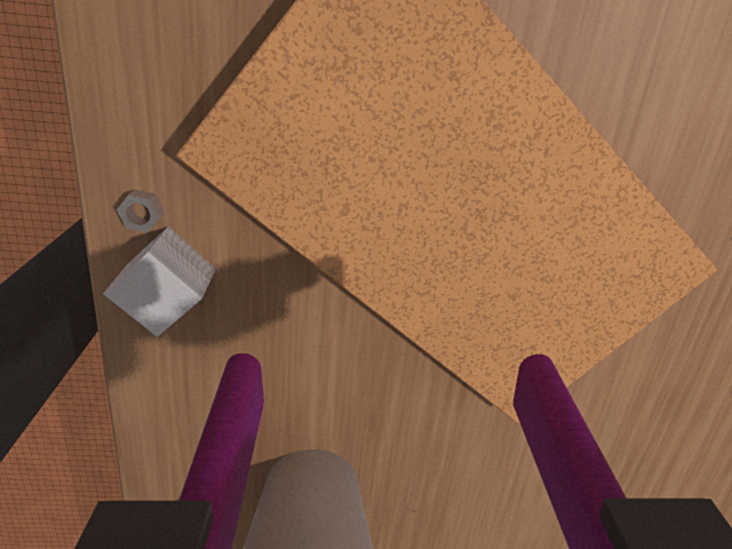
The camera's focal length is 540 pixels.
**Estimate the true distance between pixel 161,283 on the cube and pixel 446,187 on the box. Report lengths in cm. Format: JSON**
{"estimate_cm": 12.8}

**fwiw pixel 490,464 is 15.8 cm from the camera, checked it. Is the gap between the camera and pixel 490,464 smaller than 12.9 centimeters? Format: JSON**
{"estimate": false}

